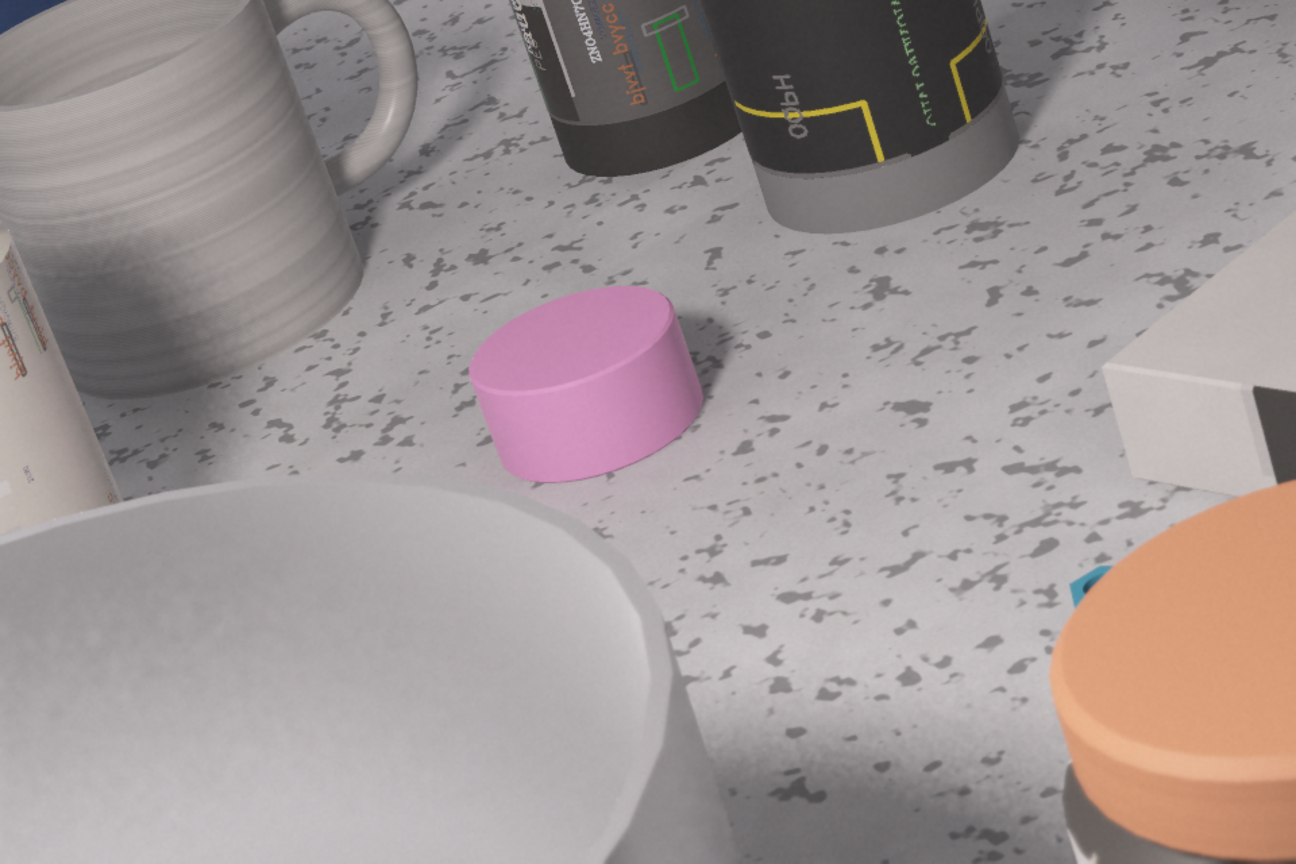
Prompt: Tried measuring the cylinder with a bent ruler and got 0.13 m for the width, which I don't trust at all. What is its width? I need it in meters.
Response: 0.046 m

